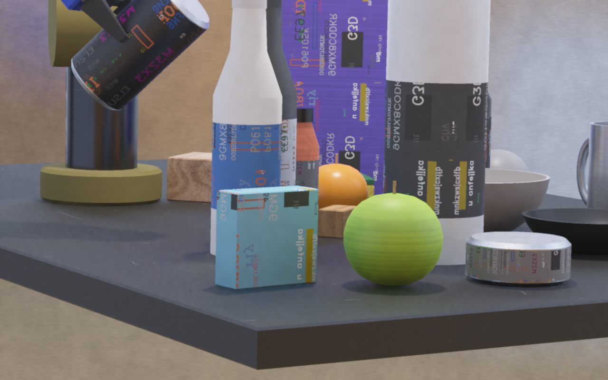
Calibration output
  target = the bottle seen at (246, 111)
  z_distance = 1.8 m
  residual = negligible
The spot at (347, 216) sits 2 m from the camera.
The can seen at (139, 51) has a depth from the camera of 1.9 m.
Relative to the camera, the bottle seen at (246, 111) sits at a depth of 1.8 m.
